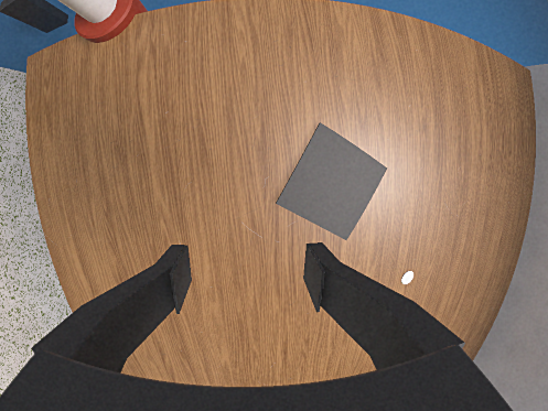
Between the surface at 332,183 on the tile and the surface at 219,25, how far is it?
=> Roughly 23.4 centimeters.
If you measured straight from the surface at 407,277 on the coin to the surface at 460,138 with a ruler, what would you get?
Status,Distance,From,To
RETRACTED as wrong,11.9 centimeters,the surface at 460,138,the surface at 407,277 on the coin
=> About 23.7 centimeters apart.
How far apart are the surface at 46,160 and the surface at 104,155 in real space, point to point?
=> Roughly 10.6 centimeters in a straight line.
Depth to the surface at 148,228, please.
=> About 28.3 centimeters from the camera.
